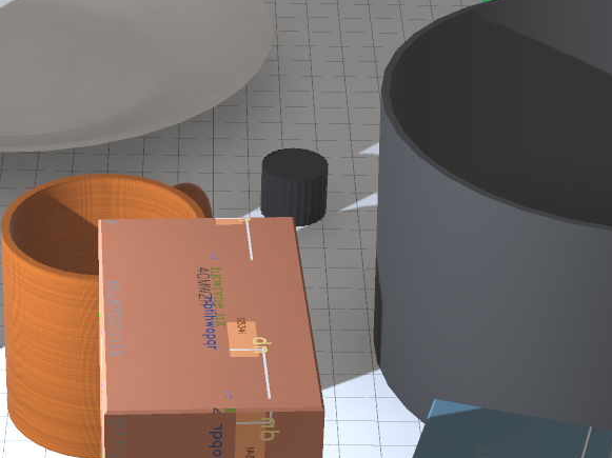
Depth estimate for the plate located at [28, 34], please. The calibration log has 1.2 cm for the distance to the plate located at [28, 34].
That 1.2 cm doesn't fit this picture. I'd estimate 1.235 m.
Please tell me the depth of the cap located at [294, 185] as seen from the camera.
roughly 1.083 m
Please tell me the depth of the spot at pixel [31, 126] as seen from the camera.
roughly 1.154 m
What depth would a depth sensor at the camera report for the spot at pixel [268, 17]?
roughly 1.214 m
